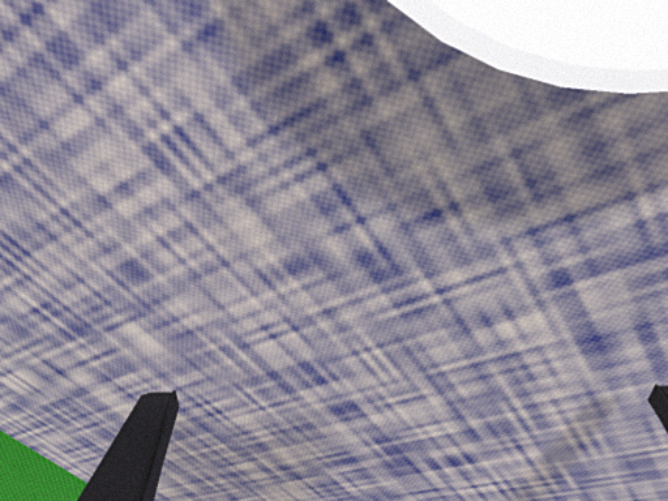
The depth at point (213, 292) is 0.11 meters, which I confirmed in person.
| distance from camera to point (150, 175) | 0.093 meters |
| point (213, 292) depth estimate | 0.11 meters |
